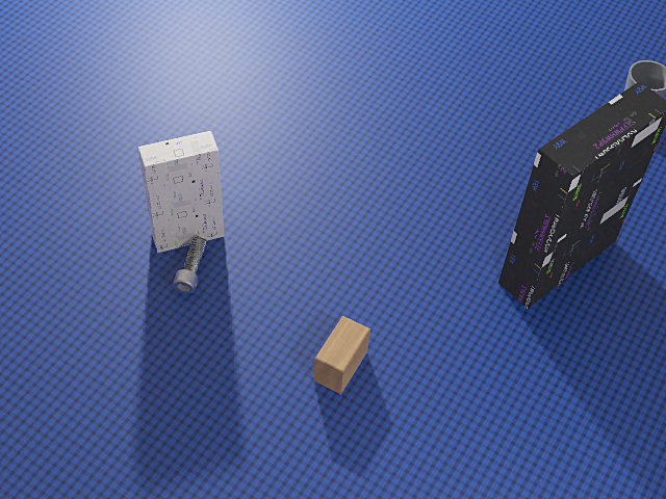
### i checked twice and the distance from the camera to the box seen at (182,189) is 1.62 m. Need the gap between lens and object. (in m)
1.62

